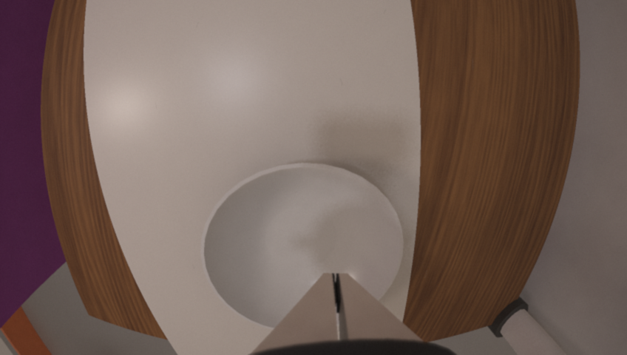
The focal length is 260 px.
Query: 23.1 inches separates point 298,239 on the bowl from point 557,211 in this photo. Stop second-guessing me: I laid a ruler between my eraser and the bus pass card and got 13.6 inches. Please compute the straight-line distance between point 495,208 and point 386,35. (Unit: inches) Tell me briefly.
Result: It comes to 11.1 inches.
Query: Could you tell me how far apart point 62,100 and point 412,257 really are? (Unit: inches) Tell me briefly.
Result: I get 20 inches.
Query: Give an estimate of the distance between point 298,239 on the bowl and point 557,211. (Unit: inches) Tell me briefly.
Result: It comes to 23.1 inches.
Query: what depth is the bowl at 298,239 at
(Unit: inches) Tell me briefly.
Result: That's 11 inches.
